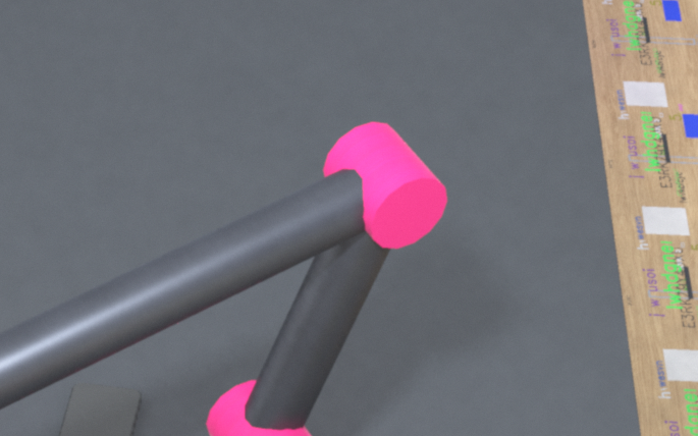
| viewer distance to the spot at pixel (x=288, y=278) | 260 cm. |
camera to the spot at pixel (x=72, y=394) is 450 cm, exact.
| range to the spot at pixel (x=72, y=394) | 450 cm. |
